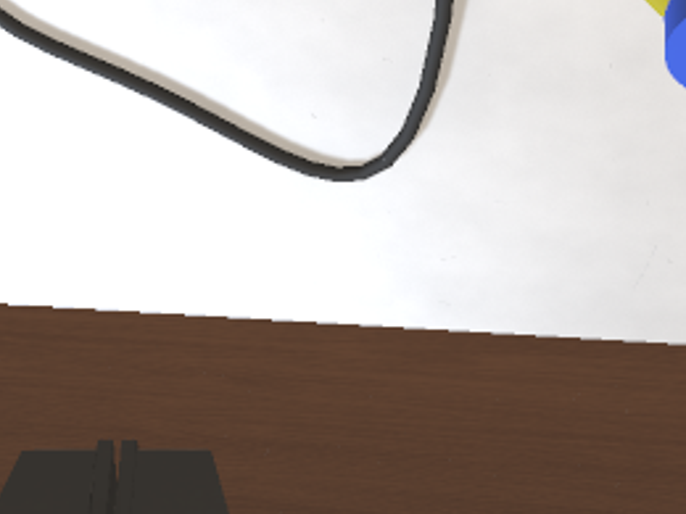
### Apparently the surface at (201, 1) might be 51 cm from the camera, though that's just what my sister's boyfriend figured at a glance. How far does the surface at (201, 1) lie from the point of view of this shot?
54.1 cm

